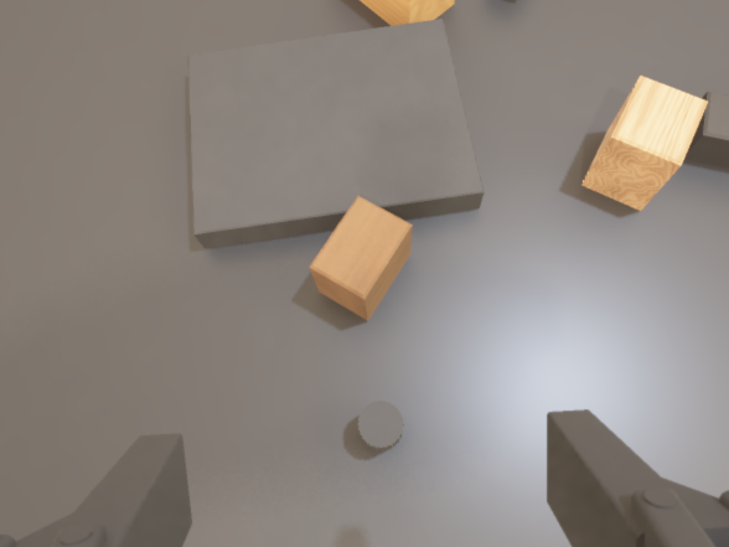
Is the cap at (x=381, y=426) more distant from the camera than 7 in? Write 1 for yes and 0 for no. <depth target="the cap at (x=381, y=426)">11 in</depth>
1
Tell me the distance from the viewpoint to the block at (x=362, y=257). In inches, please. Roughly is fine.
~11 in
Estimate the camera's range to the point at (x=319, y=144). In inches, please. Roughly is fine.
~13 in
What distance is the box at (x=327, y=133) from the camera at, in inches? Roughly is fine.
~13 in
